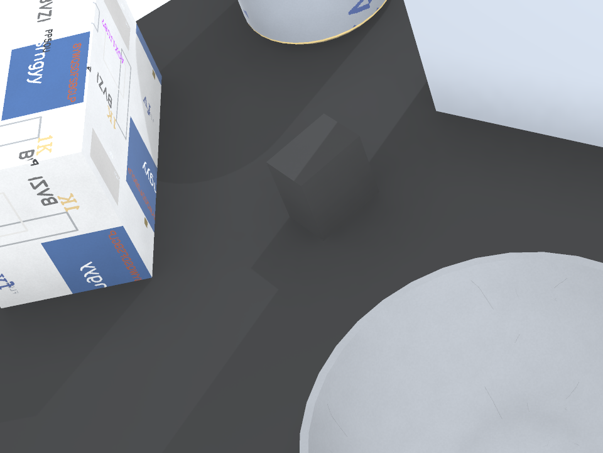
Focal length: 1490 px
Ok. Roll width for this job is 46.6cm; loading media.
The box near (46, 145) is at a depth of 56.2cm.
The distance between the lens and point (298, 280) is 59cm.
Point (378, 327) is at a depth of 51.6cm.
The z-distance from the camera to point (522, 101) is 59.5cm.
